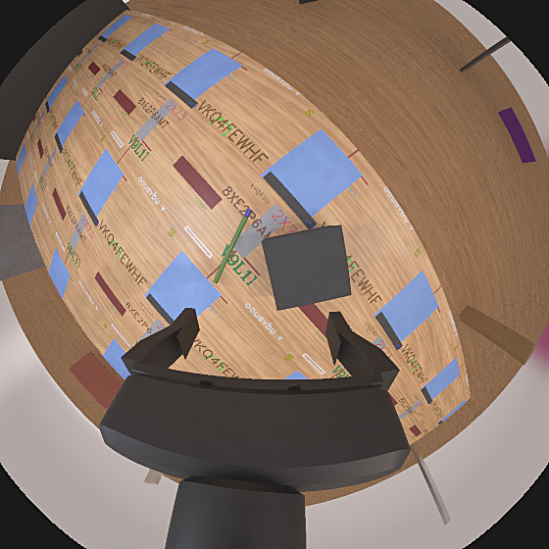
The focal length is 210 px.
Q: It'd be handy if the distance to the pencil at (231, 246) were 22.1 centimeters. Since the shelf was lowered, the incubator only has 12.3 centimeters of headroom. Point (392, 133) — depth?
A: ~100.6 centimeters
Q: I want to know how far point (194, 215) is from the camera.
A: ~30 centimeters
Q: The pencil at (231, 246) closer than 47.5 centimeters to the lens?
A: yes
